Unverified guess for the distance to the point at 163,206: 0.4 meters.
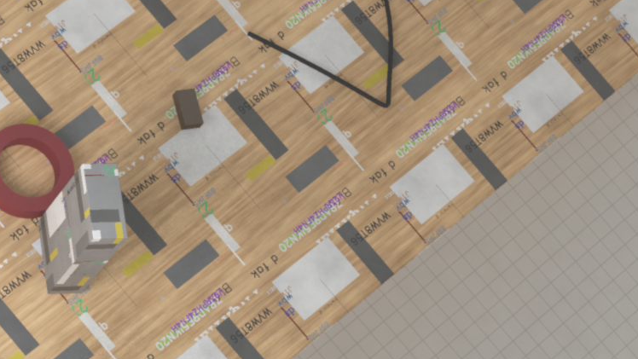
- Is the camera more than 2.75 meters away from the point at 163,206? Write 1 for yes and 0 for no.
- 1
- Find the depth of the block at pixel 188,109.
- approximately 4.22 meters
